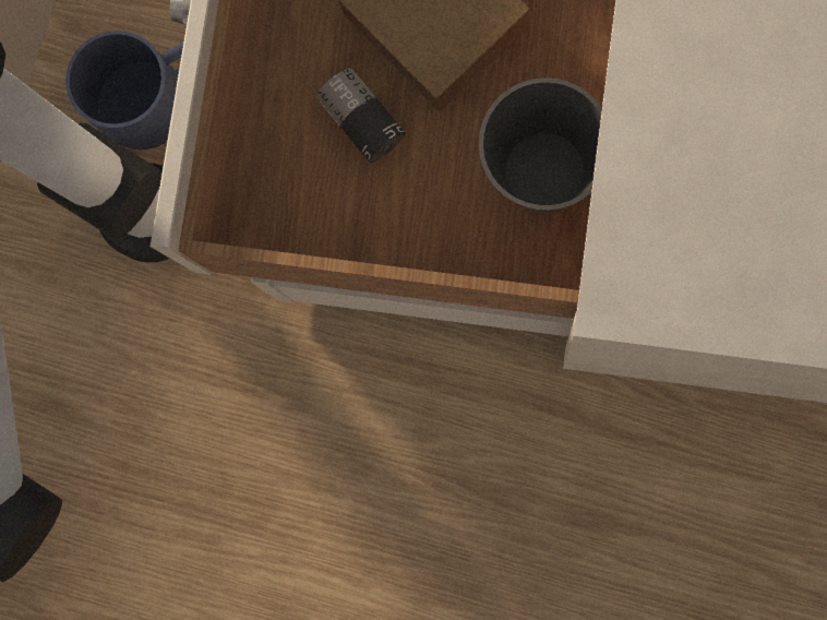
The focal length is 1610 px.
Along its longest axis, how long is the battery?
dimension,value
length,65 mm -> 65 mm
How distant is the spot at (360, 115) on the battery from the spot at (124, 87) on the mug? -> 305 mm
